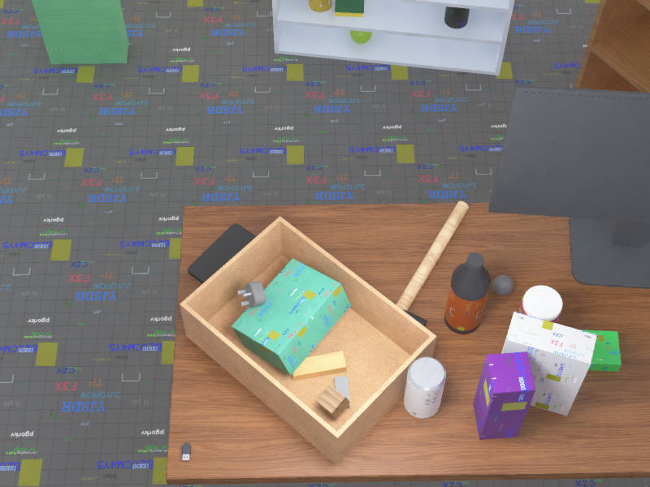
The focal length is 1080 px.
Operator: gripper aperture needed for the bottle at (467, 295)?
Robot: About 0.07 metres.
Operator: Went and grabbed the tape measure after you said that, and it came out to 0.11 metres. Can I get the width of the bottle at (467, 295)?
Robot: 0.11 metres.
